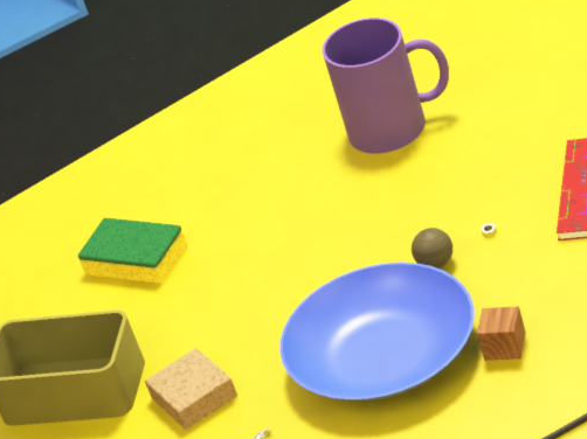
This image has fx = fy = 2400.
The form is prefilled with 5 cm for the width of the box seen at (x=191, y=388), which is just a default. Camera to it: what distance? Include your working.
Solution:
True span: about 6.5 cm
Opposite edges: (161, 407), (220, 369)
Apparent span = sqrt((220 - 161)^2 + (407 - 369)^2) = 70 px
Depth = focal length * true span / apparent span = 2400 * 6.5 / 70 = 222.9 cm
